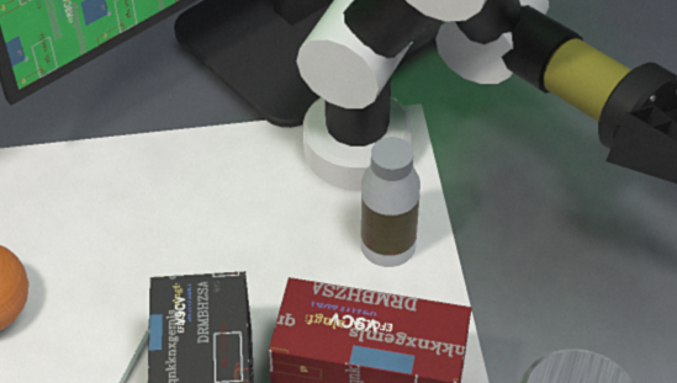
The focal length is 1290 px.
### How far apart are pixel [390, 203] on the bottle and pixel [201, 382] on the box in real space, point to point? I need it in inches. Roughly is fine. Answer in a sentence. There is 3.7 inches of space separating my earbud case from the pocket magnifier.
Pixel [390, 203] on the bottle and pixel [201, 382] on the box are 8 inches apart.

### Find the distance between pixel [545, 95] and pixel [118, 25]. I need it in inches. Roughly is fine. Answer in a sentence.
Pixel [545, 95] and pixel [118, 25] are 14 inches apart.

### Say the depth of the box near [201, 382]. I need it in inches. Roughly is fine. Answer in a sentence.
The depth at the box near [201, 382] is 32 inches.

